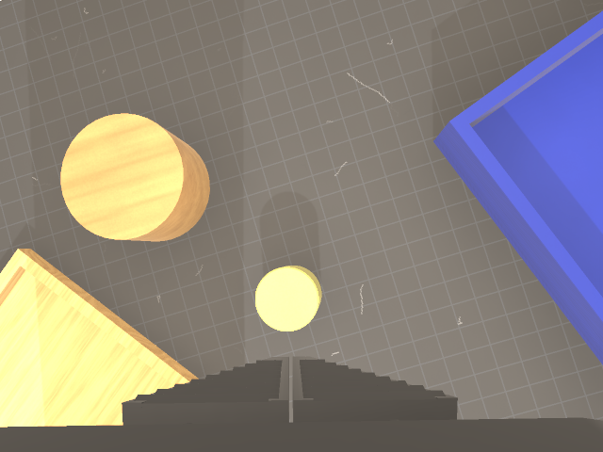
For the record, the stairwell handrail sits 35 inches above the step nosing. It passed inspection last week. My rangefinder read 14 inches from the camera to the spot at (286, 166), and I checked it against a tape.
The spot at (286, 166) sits 14 inches from the camera.
